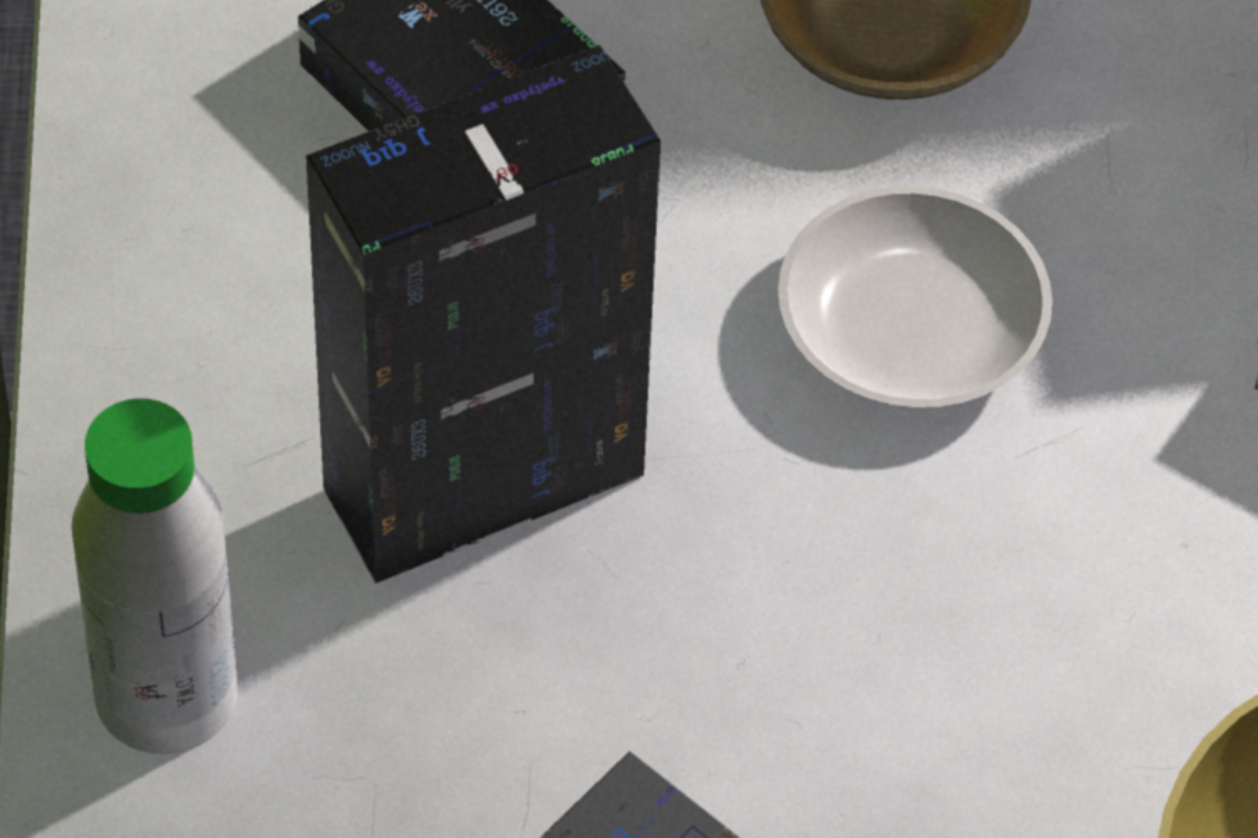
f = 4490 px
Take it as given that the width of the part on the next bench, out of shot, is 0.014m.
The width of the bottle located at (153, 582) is 0.04m.
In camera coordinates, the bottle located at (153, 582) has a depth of 1.26m.
